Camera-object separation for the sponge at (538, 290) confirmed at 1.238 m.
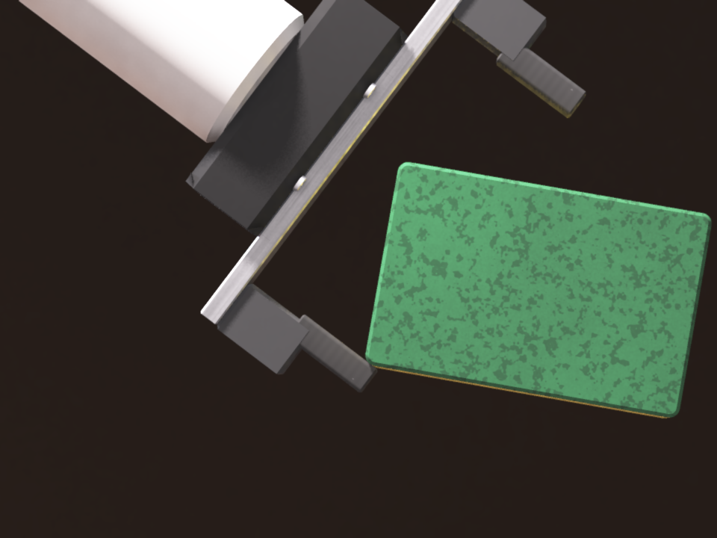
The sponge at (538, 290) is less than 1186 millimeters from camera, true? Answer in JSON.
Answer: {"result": false}
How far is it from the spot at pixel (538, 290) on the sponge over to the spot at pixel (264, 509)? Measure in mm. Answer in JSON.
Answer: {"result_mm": 649}
